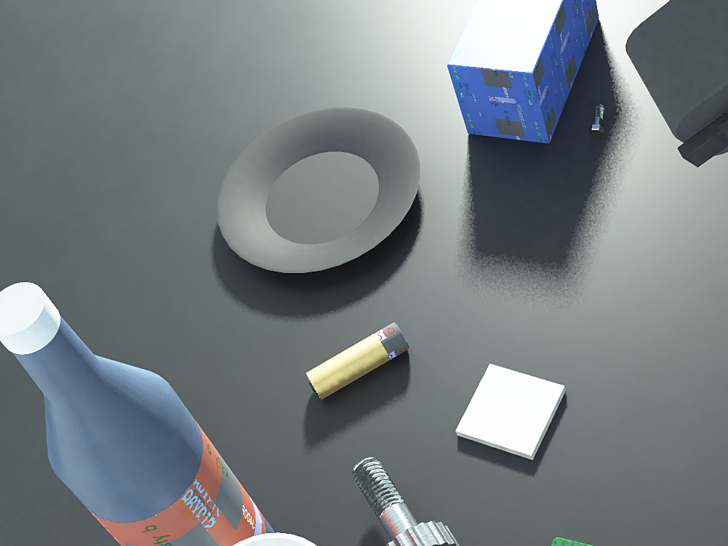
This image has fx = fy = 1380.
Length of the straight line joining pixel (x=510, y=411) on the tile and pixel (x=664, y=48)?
0.402 metres

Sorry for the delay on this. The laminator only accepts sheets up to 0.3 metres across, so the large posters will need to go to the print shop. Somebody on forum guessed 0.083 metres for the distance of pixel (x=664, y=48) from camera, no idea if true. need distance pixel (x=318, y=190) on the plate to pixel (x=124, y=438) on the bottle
0.386 metres

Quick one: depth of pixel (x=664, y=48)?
0.532 metres

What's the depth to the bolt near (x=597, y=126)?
1.011 metres

